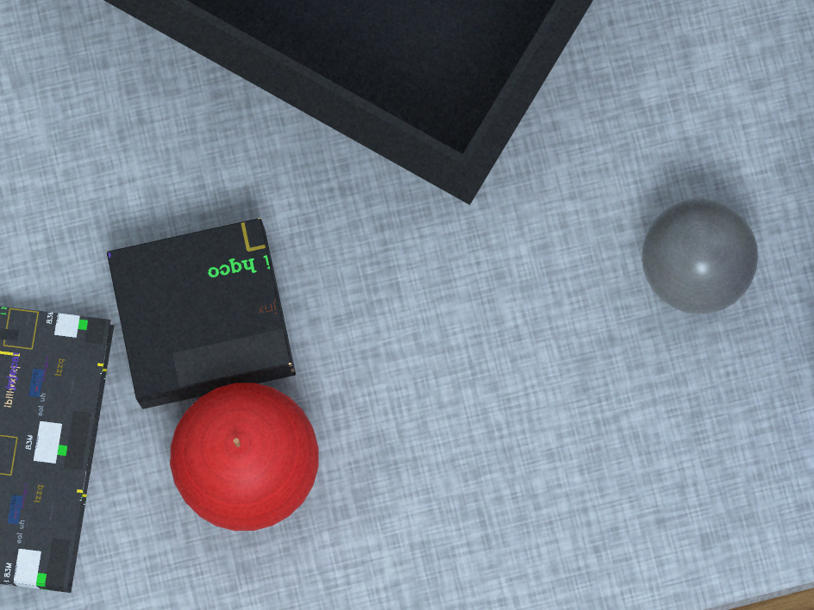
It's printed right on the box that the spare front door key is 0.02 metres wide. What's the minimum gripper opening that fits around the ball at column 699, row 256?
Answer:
Just about 0.06 metres.
